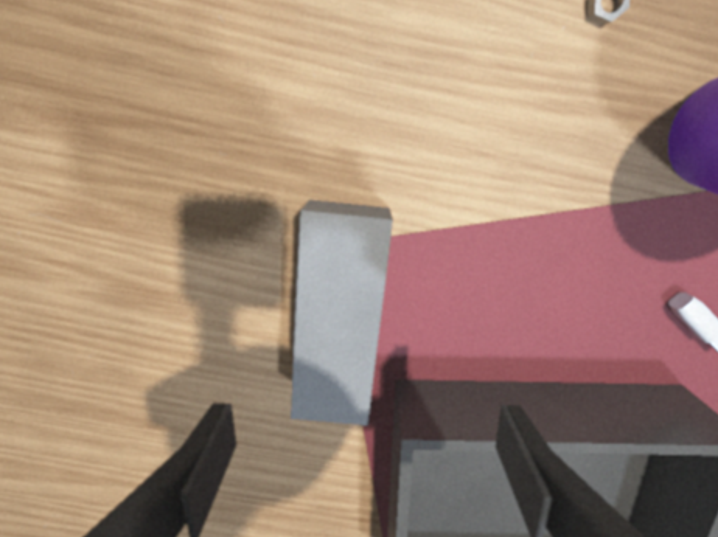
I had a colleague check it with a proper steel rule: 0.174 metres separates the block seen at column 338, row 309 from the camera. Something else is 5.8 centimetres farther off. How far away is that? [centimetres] 23.2 centimetres
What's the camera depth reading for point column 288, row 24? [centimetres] About 17 centimetres
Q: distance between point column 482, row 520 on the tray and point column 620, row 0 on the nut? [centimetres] About 24.5 centimetres
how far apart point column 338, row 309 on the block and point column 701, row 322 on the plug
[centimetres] About 15.6 centimetres
